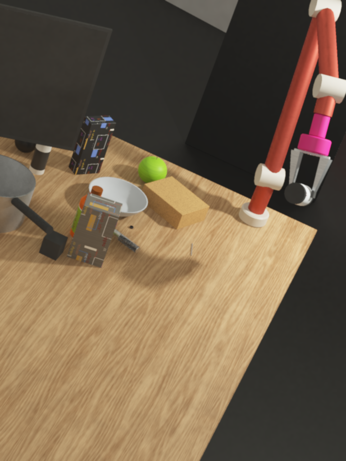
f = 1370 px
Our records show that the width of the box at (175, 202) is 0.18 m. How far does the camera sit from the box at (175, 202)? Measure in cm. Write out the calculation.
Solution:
Actual size ≈ 18.0 cm (your figure)
Opposite edges: (149, 182), (198, 222)
Size in pixels = sqrt((198 - 149)^2 + (222 - 182)^2) = 63 px
Distance from the camera = focal length * actual size / size in pixels = 1370 * 18.0 / 63 = 391.4 cm
